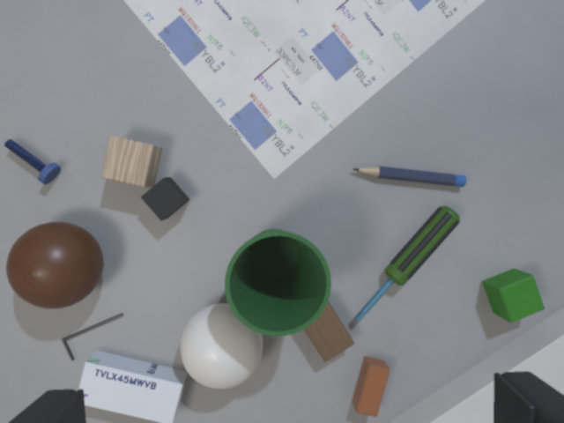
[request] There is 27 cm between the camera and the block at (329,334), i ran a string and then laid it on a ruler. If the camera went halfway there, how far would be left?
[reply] That comes to 13.5 cm.
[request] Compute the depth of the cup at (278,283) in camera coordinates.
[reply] 27.3 cm.
